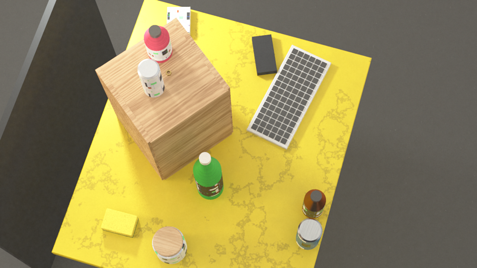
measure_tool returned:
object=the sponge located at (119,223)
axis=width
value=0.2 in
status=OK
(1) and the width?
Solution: That 0.2 in doesn't fit this picture. I'd estimate 0.2 feet.
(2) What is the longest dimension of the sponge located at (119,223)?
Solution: Approx. 0.3 feet
